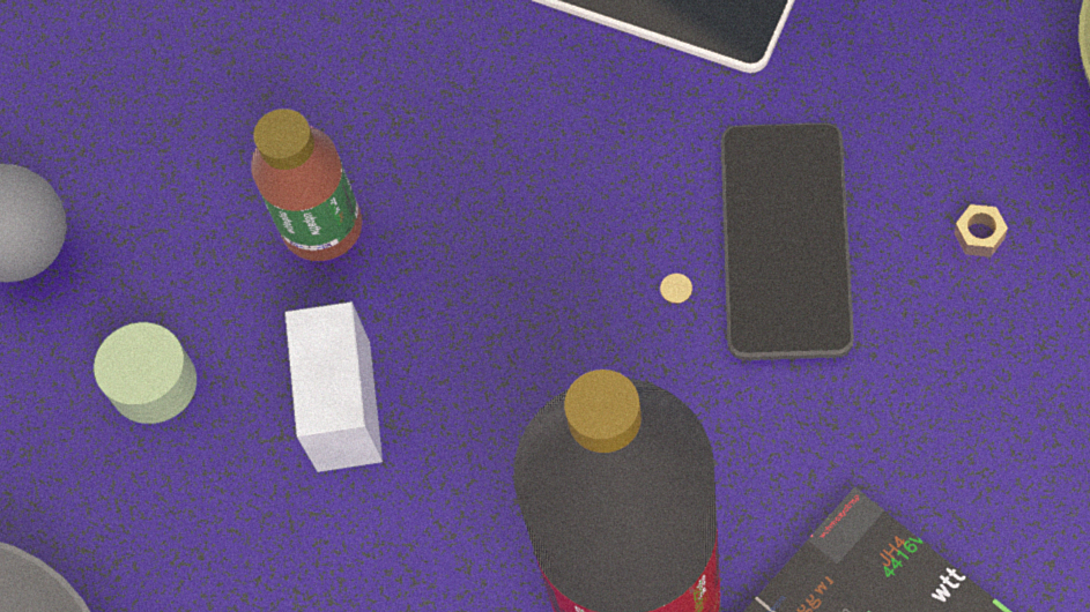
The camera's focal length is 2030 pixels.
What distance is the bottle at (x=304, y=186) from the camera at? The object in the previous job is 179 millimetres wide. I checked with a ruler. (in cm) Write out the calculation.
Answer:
Real size: about 4.6 cm
Edges: (264, 201), (342, 168)
Apparent size = sqrt((342 - 264)^2 + (201 - 168)^2) = 85 px
Distance from the camera = focal length * real size / apparent size = 2030 * 4.6 / 85 = 109.9 cm
